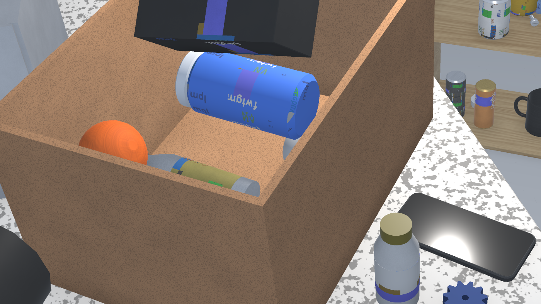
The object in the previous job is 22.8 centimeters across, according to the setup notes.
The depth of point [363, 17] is 108.5 centimeters.
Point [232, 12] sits 92.9 centimeters from the camera.
